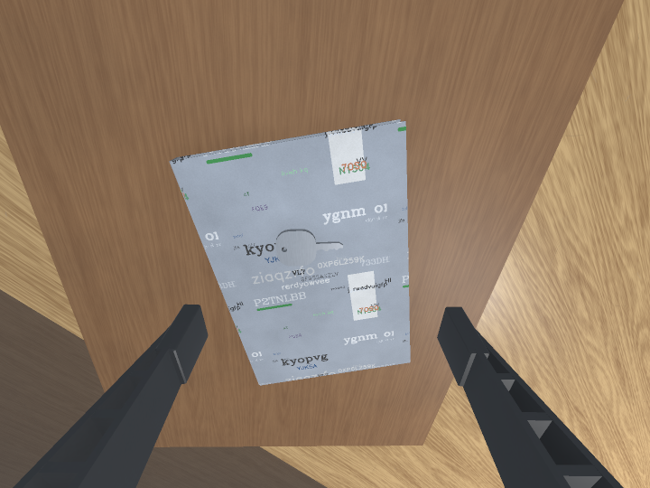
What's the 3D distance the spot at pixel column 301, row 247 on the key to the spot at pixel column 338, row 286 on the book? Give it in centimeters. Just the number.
4.6

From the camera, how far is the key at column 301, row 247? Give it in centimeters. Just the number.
19.8

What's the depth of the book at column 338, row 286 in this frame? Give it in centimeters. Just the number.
22

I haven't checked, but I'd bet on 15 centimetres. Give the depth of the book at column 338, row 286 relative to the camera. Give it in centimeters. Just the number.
22

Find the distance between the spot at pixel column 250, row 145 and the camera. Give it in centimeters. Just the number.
17.9

